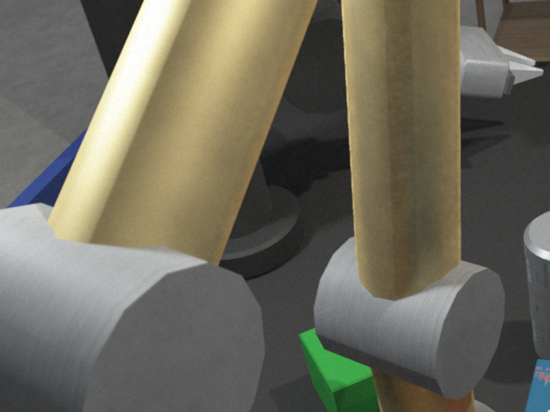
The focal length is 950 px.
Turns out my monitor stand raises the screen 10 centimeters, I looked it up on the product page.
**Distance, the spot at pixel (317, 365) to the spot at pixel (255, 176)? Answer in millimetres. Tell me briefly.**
Close to 254 mm.

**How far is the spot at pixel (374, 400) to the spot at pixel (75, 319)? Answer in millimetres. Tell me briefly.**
I'd say 482 mm.

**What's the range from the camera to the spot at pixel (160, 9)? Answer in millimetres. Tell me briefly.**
Maybe 359 mm.

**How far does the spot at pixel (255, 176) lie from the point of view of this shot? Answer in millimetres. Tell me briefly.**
The camera is 944 mm from the spot at pixel (255, 176).

